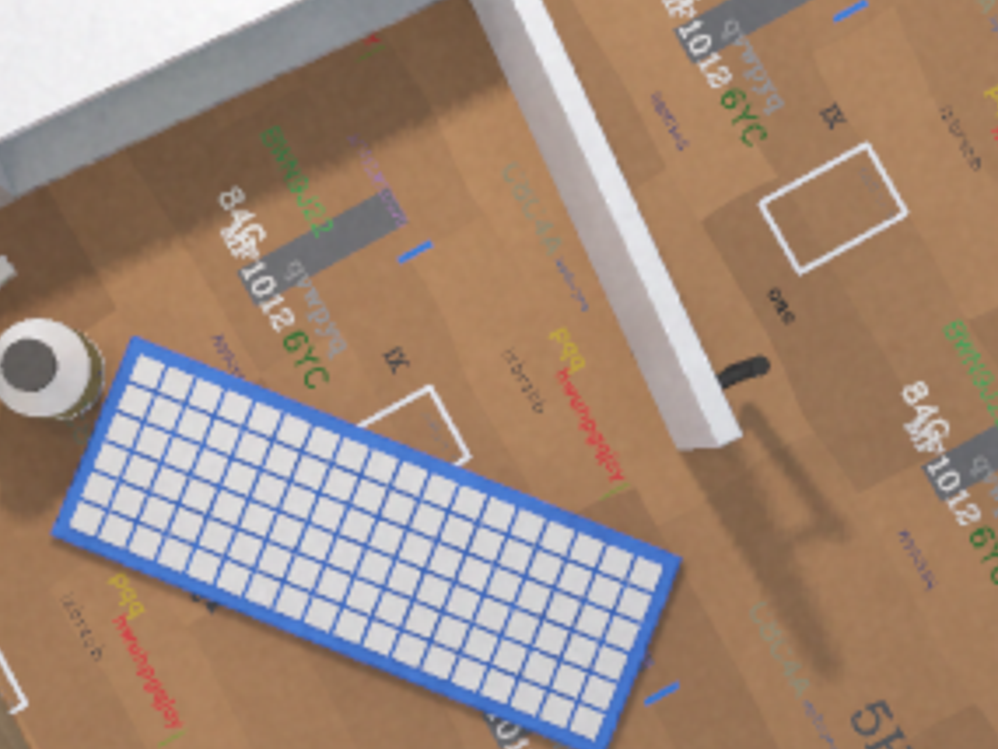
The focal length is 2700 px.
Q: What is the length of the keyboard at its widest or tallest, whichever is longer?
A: about 0.36 m
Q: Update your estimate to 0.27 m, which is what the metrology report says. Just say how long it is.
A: 0.27 m
